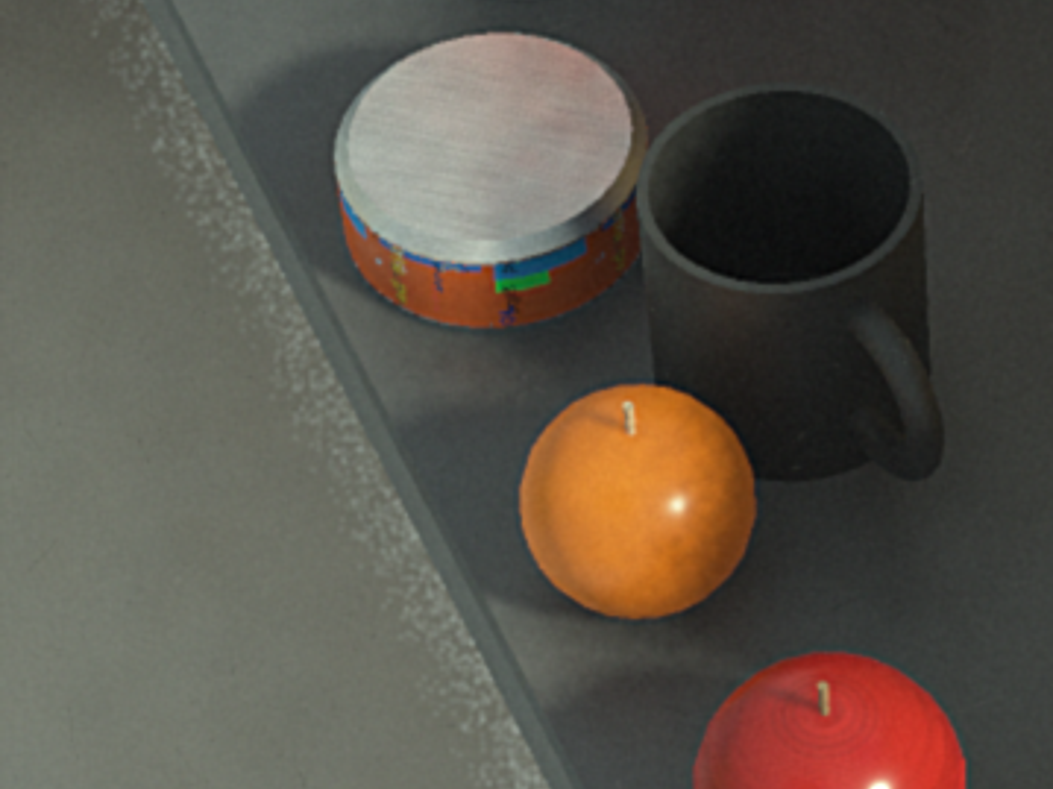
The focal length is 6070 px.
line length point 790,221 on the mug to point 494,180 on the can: 0.08 m
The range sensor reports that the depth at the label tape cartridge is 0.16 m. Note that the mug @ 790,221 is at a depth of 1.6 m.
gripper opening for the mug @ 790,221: 0.07 m
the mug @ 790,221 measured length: 0.1 m
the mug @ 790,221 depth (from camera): 1.6 m
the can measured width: 0.08 m
